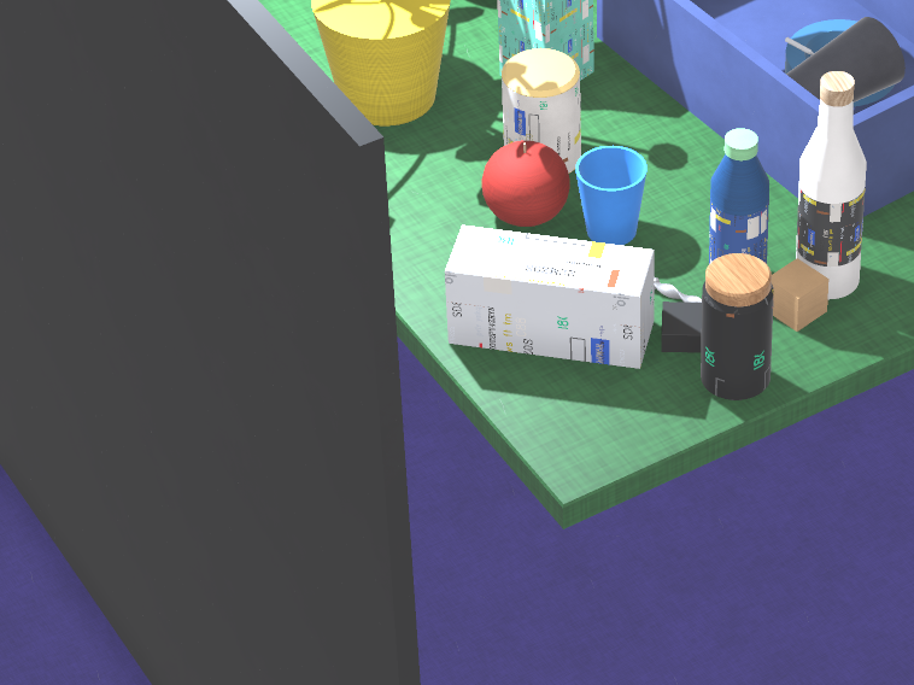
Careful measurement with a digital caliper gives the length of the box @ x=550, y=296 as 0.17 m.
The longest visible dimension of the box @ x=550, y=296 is 0.17 m.
